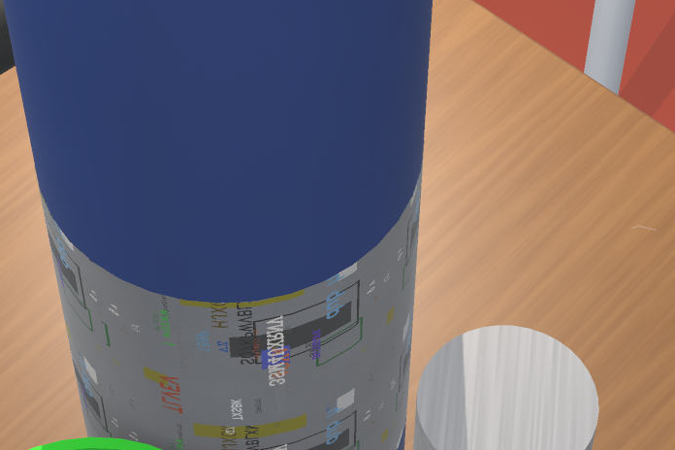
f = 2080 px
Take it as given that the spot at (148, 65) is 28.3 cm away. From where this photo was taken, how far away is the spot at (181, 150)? The depth is 29.7 cm.
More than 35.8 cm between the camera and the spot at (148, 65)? no
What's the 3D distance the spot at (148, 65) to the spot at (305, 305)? 6.6 cm
